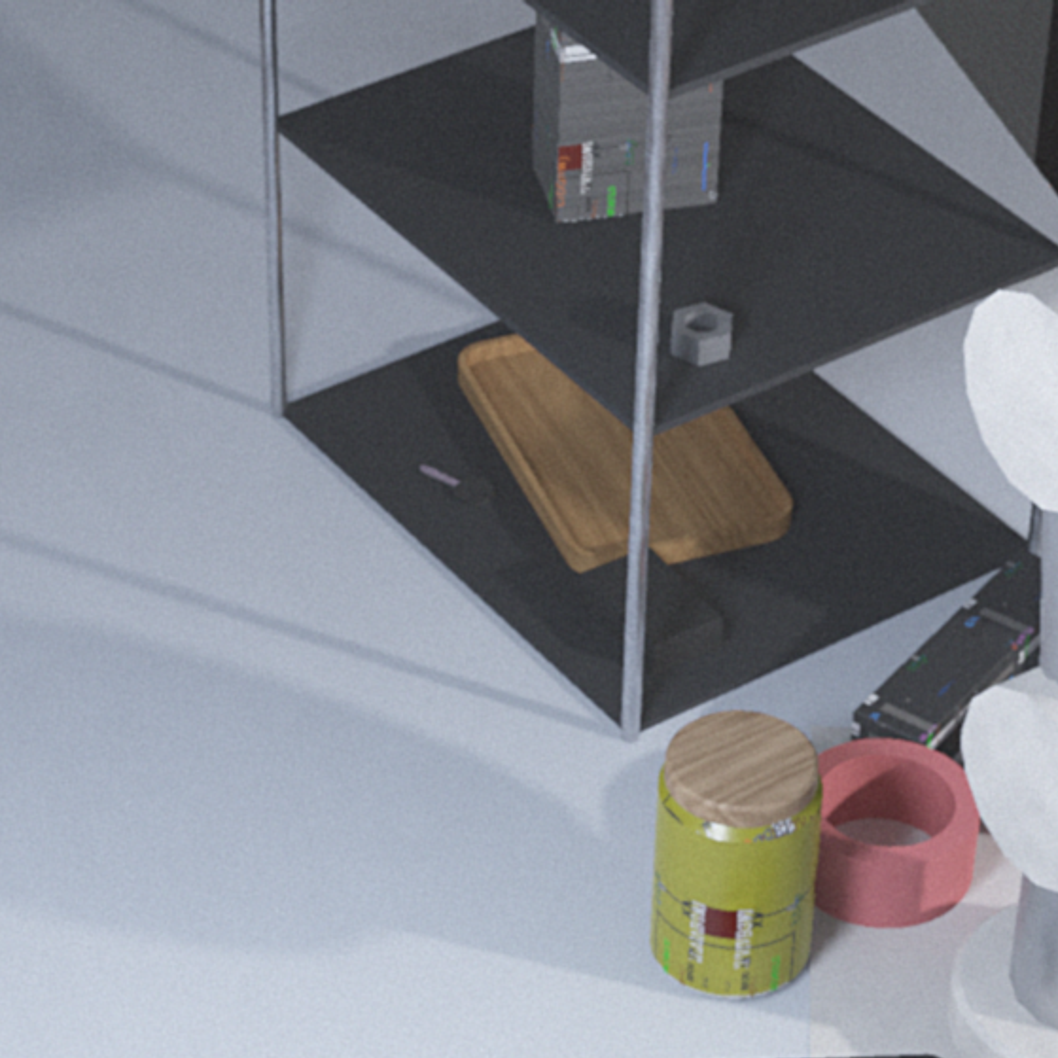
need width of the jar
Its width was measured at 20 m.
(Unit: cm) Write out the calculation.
20 m can't be right, so I'll go by the picture.
Distance ≈ 212.5 cm
Opposite edges: (653, 849), (816, 858)
Size in the image = √((816 - 653)² + (858 - 849)²) = 163 px
Focal length ≈ 4050 px
Real size = distance × size in the image / focal length = 212.5 × 163 / 4050 = 8.6 cm
